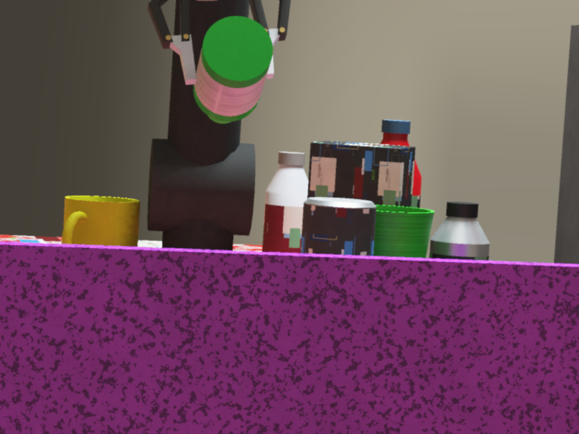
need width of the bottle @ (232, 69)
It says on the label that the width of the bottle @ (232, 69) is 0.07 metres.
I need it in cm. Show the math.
True size ≈ 7.0 cm (as stated)
There's nothing to calculate: the width is 7.0 cm.
